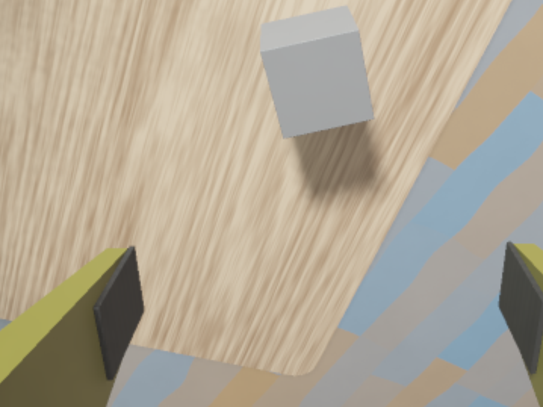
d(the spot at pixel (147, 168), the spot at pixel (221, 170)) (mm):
46
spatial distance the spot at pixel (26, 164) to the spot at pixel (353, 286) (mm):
234
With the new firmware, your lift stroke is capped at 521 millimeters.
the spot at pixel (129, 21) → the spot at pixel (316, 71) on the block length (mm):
112
